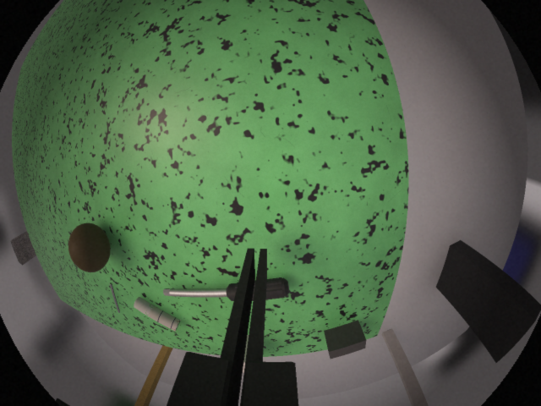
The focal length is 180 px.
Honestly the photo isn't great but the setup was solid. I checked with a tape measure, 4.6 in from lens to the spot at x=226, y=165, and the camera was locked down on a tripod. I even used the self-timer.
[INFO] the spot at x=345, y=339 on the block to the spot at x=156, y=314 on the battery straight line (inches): 8.3
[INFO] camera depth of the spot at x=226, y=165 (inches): 4.6
